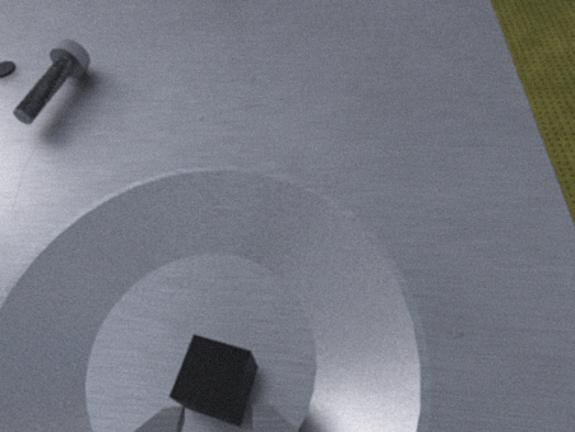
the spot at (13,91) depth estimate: 27 cm.
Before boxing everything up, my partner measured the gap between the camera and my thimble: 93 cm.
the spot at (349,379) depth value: 14 cm.
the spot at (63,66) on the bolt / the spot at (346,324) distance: 24 cm.
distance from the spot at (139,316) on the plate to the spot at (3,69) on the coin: 24 cm.
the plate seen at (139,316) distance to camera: 17 cm.
